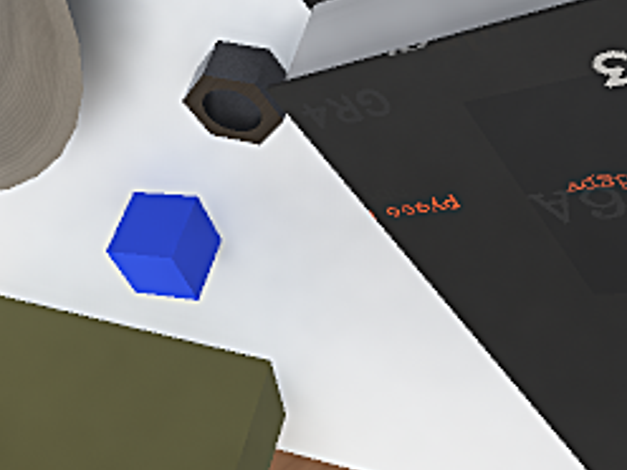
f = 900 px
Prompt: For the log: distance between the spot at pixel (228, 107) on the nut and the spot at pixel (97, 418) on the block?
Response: Roughly 15 centimetres

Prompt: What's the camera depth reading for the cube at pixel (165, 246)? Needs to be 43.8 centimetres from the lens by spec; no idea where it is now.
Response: Roughly 22.8 centimetres

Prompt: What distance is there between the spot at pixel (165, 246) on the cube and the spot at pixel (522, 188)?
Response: Roughly 10 centimetres

